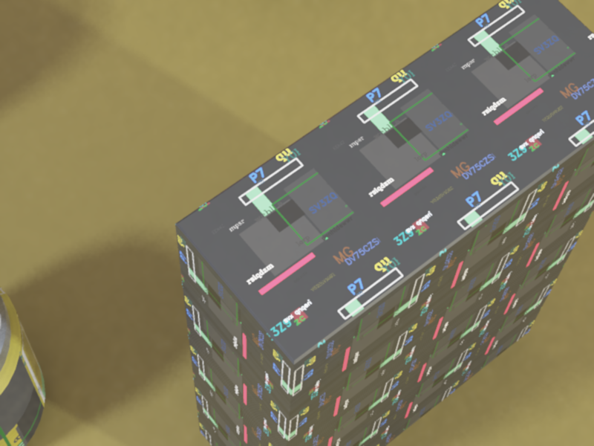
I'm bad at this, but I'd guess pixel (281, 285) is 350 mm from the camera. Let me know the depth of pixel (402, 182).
425 mm from the camera.
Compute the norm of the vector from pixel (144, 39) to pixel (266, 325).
Roughly 355 mm in a straight line.
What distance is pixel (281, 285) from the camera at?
407 mm, roughly.
